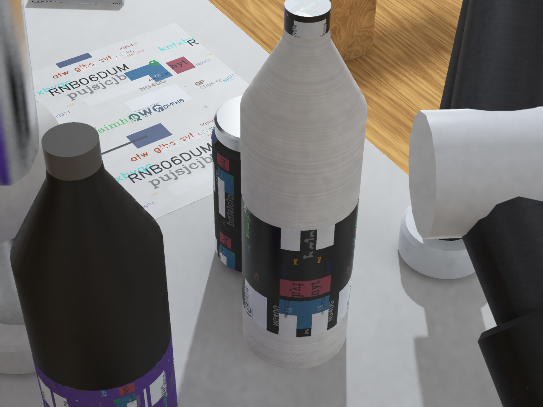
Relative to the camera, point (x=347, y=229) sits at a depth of 27.9 inches.
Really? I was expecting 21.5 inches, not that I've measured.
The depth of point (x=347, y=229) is 27.9 inches.
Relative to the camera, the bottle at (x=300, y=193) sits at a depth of 26.1 inches.
